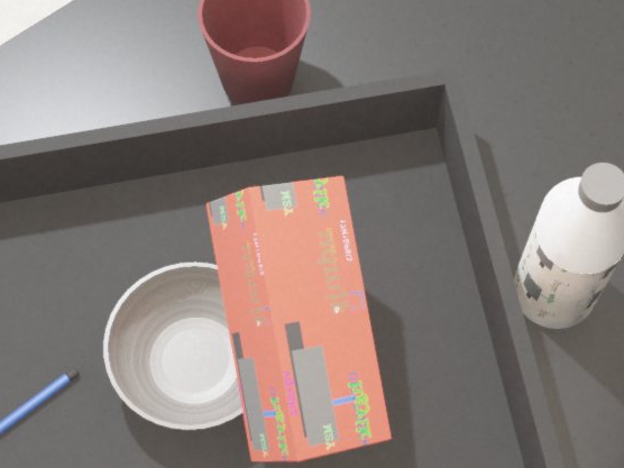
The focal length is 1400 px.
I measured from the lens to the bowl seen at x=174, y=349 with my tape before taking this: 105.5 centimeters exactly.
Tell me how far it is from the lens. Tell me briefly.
It's 105.5 centimeters.
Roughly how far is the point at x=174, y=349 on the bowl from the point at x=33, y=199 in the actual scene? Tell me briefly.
I get 17.2 centimeters.
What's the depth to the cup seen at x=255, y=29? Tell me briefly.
That's 114.3 centimeters.
